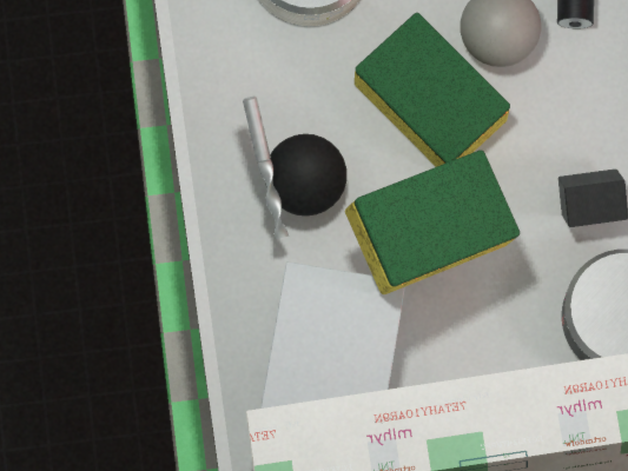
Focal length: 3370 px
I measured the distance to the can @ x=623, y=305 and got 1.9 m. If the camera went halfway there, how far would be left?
0.95 m.

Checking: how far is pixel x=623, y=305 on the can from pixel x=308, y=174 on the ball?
0.19 m.

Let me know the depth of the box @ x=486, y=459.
1.7 m.

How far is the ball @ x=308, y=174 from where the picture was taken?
1.9 m.

